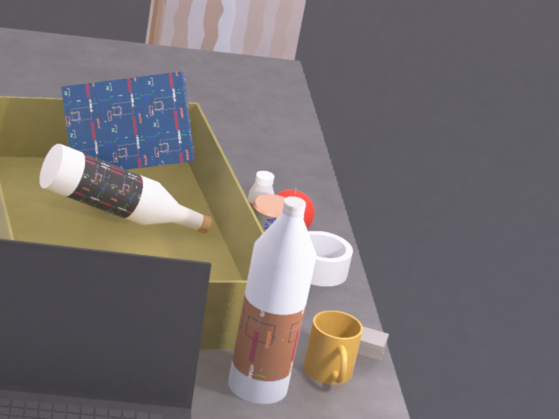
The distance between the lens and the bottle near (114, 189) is 2.46 m.
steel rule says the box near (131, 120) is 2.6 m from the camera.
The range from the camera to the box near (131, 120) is 2.6 m.
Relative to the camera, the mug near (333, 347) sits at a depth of 2.27 m.
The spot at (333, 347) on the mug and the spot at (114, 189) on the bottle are 0.48 m apart.
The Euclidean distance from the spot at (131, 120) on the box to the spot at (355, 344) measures 0.6 m.
